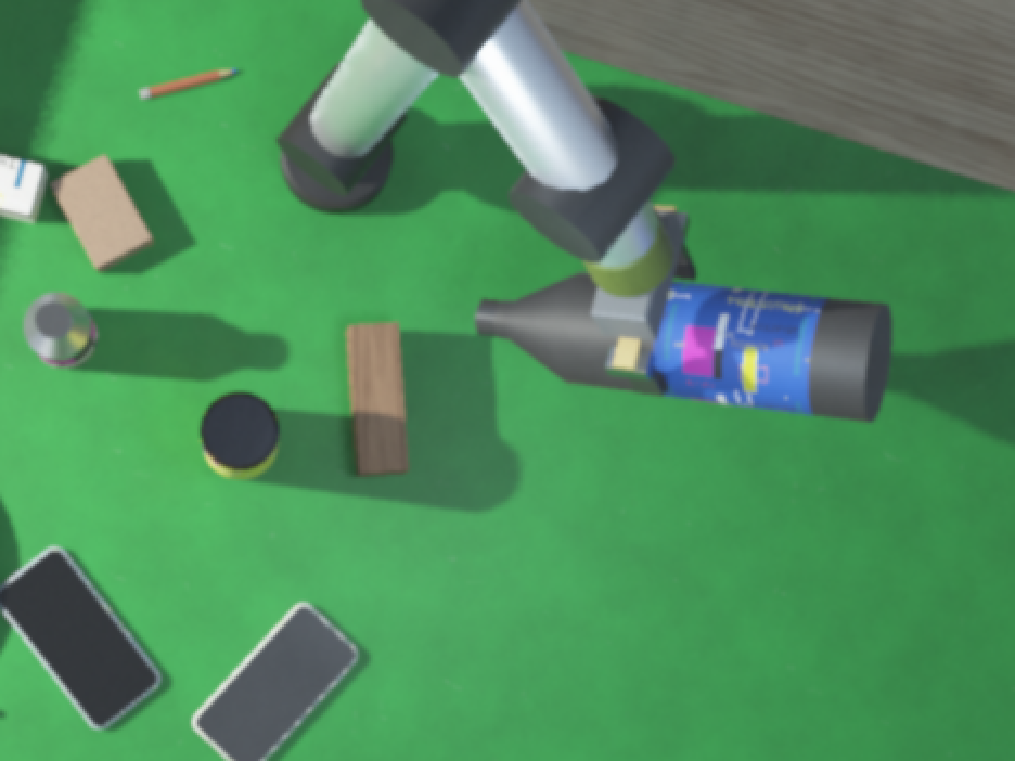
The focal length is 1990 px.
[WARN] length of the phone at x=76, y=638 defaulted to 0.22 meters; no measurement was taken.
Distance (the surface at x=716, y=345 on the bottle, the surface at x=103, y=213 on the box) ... 0.57 meters
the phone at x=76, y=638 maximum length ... 0.15 meters
